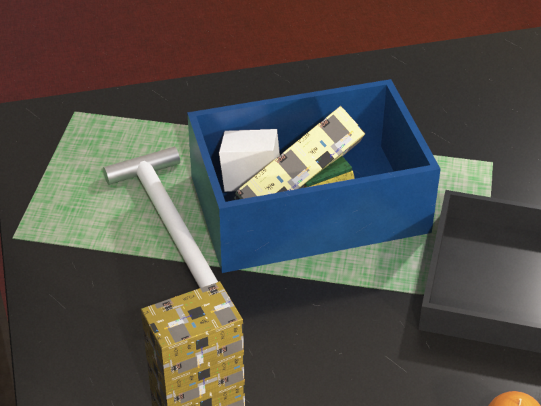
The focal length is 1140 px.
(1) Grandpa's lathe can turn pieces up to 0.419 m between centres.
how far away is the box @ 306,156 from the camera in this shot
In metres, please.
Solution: Depth: 1.53m.
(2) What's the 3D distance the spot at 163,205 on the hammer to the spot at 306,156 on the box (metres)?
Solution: Roughly 0.21m.
